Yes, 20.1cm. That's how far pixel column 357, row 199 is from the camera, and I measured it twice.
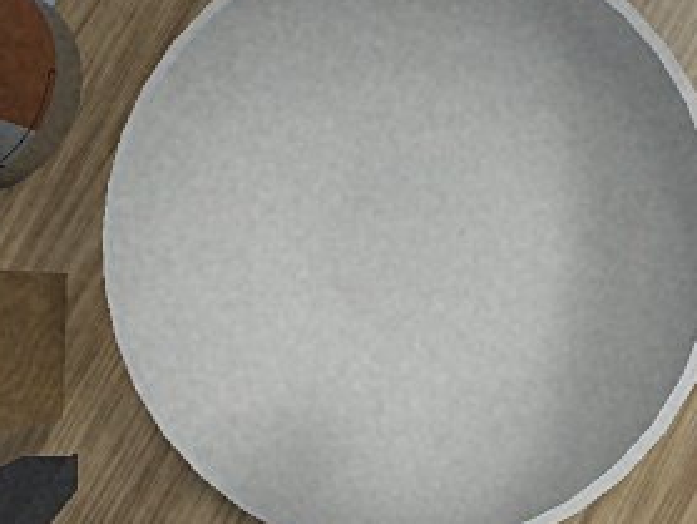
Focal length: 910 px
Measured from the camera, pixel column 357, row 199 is 20.1cm away.
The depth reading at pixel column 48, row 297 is 21.2cm.
